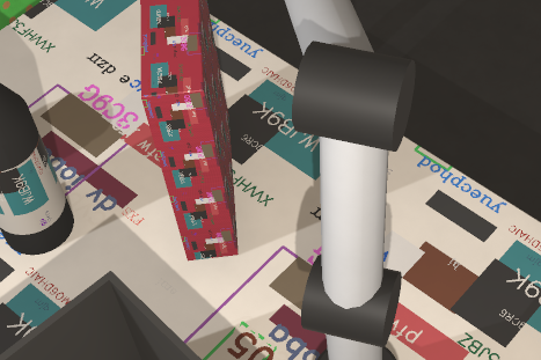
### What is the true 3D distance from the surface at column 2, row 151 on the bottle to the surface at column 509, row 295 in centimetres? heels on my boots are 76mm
52.7 cm.

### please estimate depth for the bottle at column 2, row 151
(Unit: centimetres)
106.1 cm.

